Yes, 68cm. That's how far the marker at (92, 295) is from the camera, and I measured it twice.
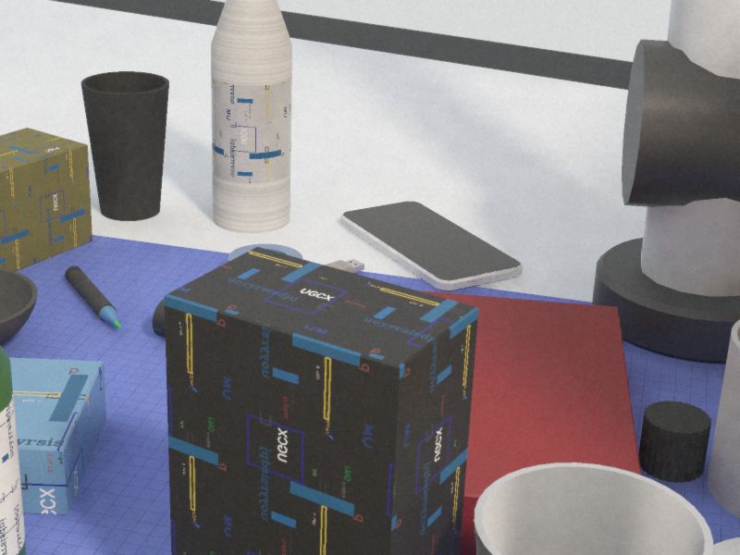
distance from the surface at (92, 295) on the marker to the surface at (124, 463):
15.5cm
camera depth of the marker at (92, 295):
68cm
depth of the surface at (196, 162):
91.3cm
